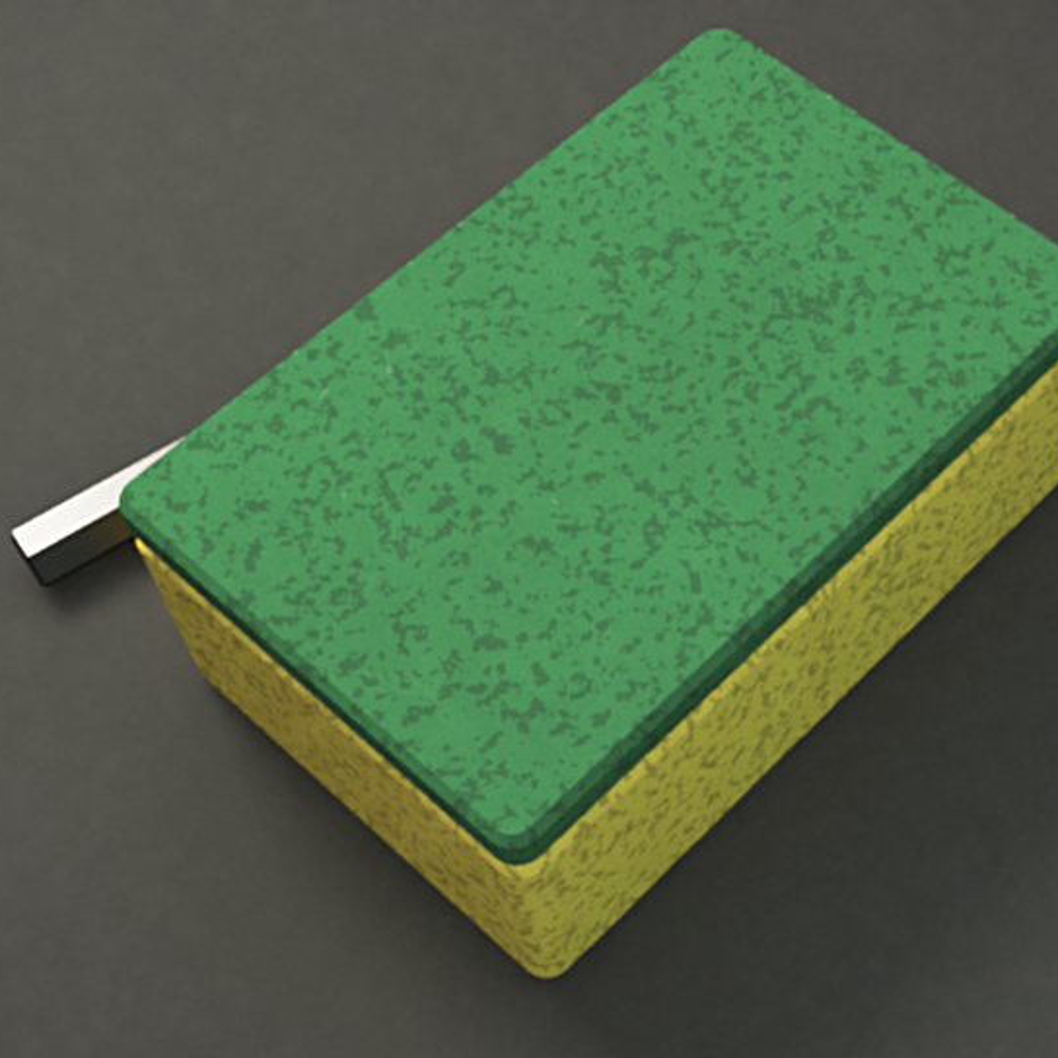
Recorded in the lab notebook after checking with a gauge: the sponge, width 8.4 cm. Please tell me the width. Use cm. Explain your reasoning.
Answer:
Physical size ≈ 8.4 cm (given)
So the width is 8.4 cm.
